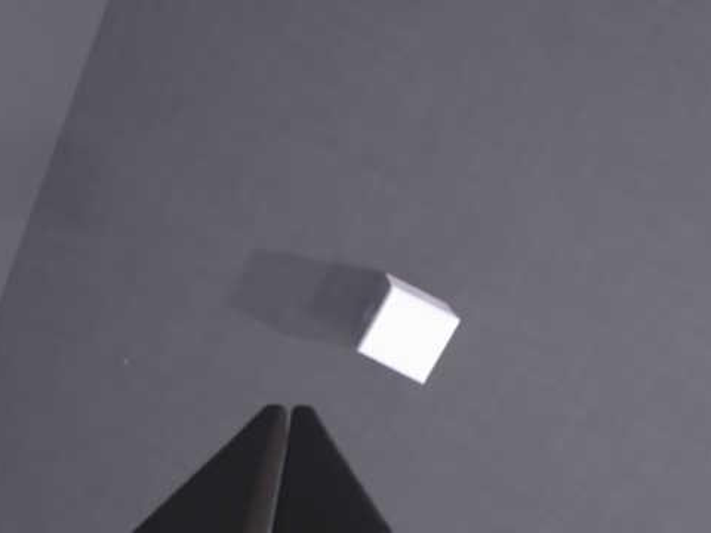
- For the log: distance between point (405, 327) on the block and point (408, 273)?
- 4 cm
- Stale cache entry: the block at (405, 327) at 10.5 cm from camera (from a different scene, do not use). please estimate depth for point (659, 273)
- 25.6 cm
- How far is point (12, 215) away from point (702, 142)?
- 34.3 cm
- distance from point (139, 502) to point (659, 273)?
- 31.2 cm
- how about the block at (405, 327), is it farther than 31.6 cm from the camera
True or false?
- false
